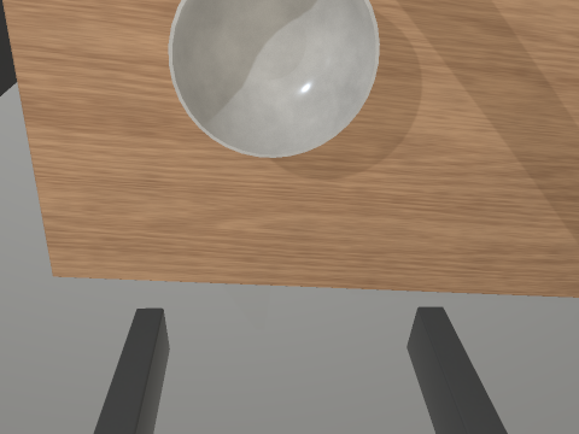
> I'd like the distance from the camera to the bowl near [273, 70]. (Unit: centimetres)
43.9 cm
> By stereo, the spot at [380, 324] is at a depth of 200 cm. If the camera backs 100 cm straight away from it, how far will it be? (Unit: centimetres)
300 cm
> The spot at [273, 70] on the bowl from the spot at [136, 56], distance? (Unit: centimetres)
12.3 cm
